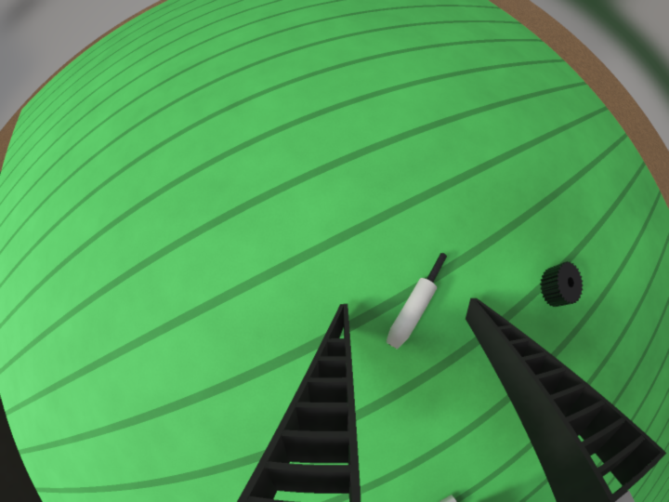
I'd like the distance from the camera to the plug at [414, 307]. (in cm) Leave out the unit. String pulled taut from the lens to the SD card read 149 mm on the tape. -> 12.3
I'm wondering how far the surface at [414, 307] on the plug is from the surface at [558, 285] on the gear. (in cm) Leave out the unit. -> 8.8
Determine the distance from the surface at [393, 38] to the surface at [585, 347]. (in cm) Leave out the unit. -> 28.8
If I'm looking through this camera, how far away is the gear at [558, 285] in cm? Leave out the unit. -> 11.8
